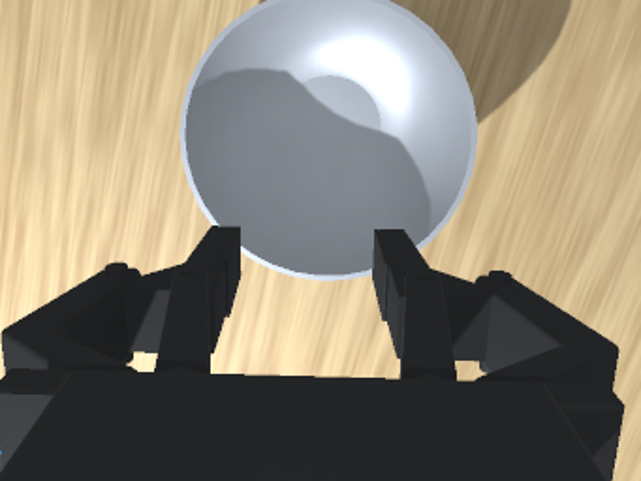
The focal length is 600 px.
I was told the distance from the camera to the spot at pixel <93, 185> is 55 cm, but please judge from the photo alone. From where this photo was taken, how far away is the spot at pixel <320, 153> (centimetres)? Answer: Roughly 36 cm from the viewpoint.
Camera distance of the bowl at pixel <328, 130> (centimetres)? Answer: 35 cm.
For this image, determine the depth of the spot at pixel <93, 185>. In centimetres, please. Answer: The camera is 38 cm from the spot at pixel <93, 185>.
